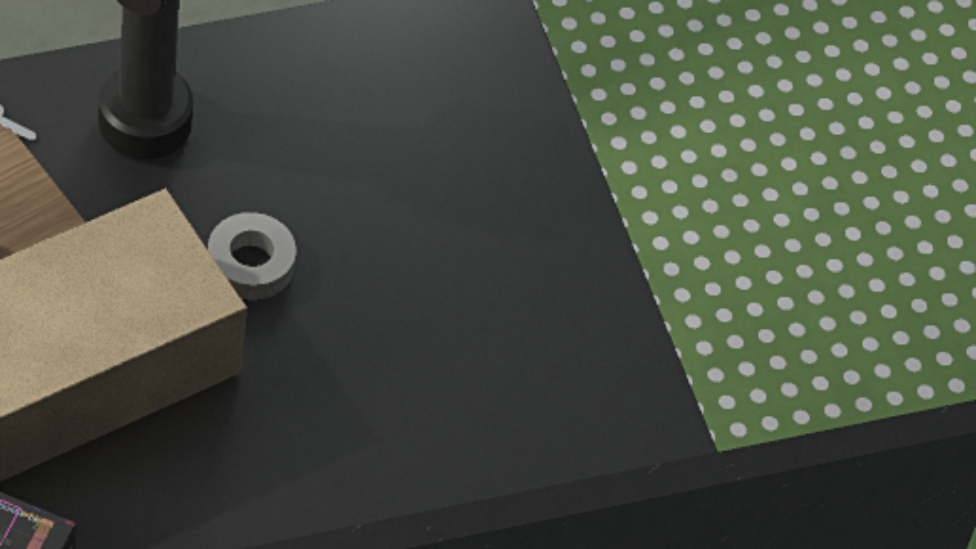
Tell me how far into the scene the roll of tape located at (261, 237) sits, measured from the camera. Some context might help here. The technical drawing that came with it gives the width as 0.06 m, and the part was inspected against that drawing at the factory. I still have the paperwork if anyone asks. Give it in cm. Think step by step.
Actual size ≈ 6.0 cm (from the question)
Edges: (226, 273), (288, 230)
Size in pixels = √((288 - 226)² + (273 - 230)²) = 75 px
Focal length ≈ 3650 px
Distance from the camera = focal length · actual size / size in pixels = 3650 · 6.0 / 75 = 292.0 cm
